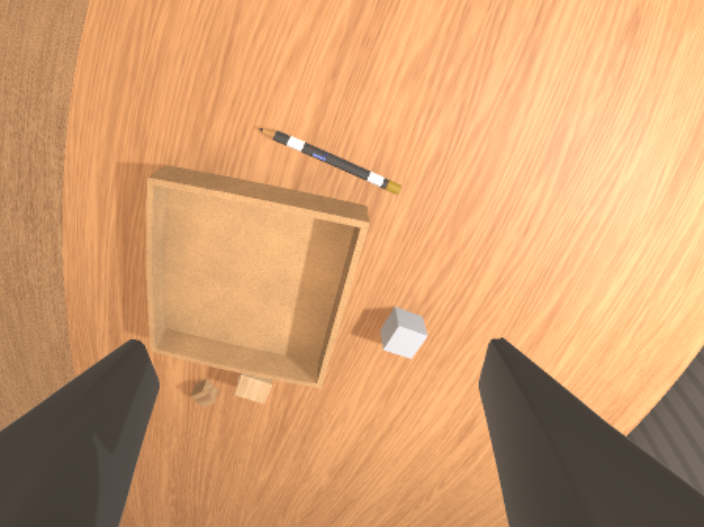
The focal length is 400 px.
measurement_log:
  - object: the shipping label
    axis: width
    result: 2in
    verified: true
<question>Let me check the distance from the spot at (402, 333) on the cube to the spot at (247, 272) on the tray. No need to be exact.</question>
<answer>7in</answer>
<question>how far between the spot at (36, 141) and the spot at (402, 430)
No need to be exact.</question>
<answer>49in</answer>
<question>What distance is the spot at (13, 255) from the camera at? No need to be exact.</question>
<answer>43in</answer>
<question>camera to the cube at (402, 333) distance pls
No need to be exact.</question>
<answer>17in</answer>
